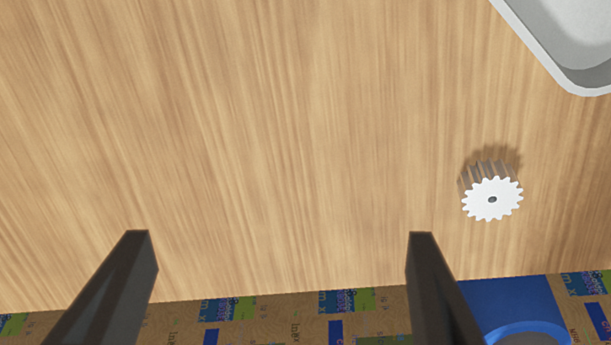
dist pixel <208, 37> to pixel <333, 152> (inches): 4.6
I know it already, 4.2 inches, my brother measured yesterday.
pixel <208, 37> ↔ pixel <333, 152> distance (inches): 4.2
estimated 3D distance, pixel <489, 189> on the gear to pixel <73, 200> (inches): 11
